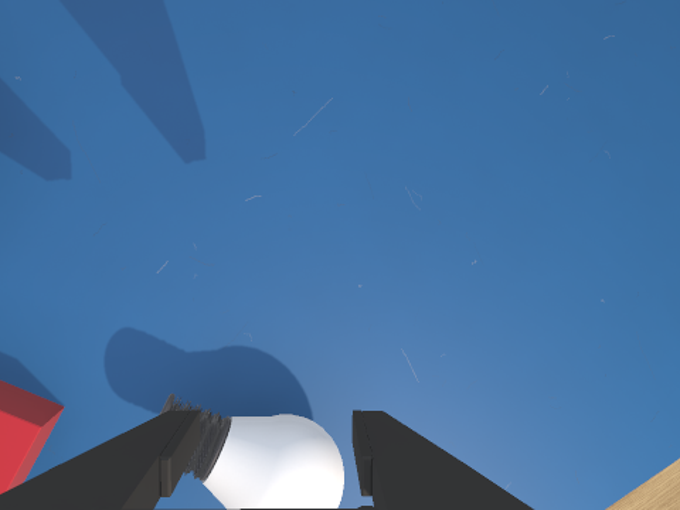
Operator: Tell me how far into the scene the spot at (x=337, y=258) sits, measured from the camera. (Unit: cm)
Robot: 23
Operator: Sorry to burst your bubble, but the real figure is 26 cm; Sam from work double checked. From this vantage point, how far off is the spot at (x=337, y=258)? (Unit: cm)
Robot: 26
